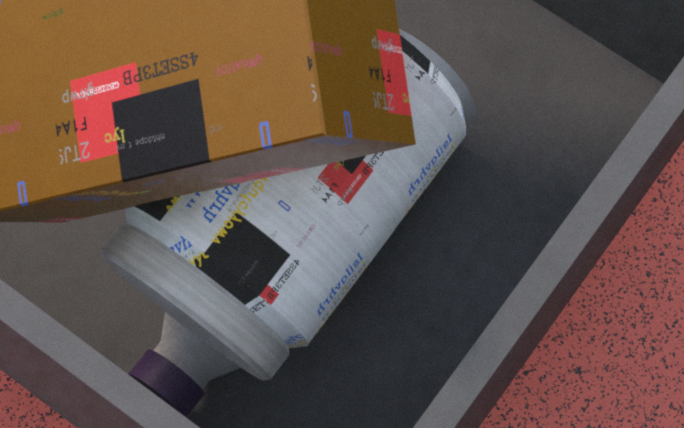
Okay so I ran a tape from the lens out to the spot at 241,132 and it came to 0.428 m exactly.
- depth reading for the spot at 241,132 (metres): 0.428
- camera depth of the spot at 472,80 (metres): 0.686
